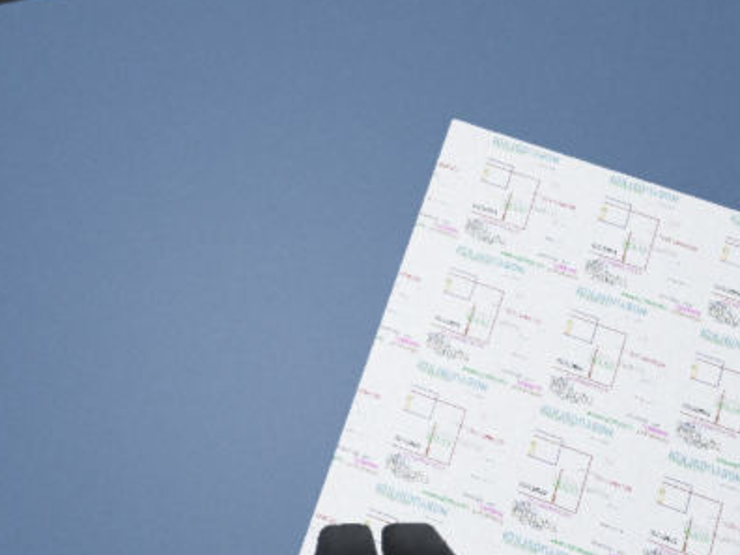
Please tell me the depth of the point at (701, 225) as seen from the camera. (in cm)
39.2 cm.
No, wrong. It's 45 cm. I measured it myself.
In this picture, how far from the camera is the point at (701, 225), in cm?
45 cm.
